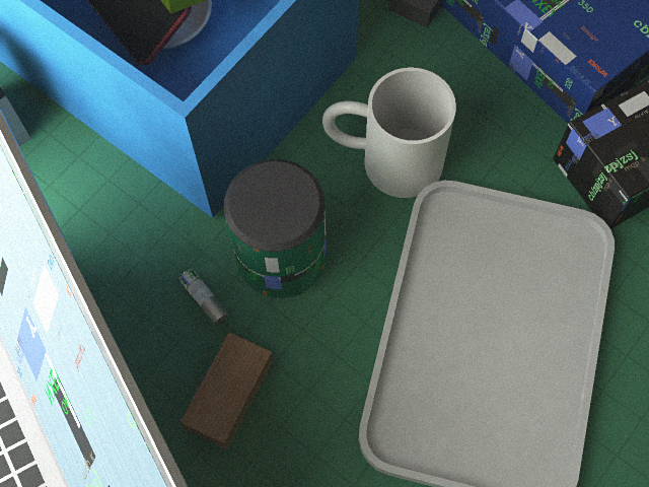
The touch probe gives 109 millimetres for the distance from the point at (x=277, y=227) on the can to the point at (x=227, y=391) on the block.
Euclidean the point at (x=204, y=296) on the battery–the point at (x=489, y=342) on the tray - 184 millimetres
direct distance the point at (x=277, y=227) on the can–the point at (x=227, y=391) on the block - 109 millimetres
